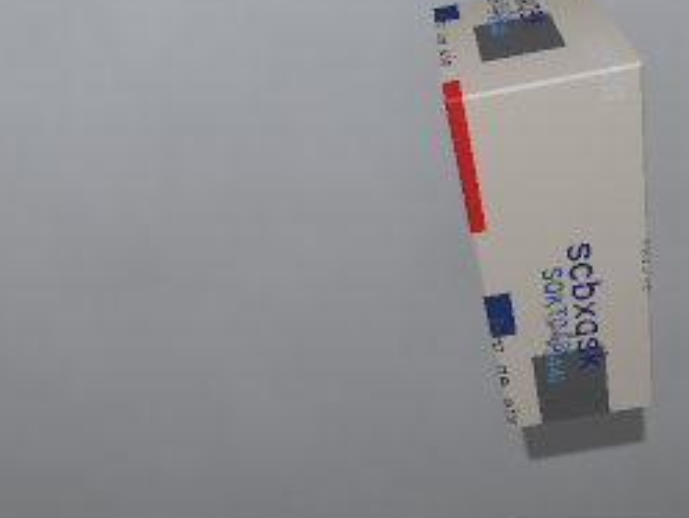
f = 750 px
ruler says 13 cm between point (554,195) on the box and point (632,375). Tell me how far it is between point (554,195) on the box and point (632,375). 13 cm
